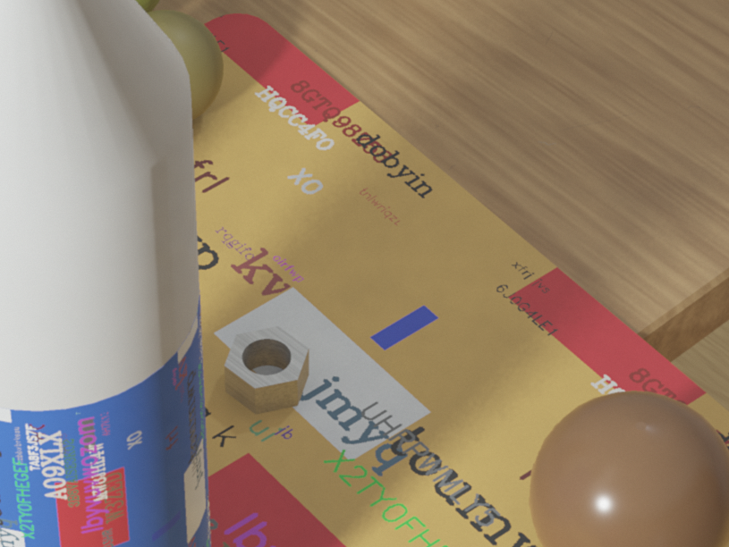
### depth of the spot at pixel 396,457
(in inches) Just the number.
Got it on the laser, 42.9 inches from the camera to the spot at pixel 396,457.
42.9

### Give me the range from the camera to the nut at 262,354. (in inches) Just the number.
43.8

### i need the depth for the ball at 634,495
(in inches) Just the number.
39.4

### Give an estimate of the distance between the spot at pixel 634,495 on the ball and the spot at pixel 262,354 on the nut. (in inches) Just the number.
6.6

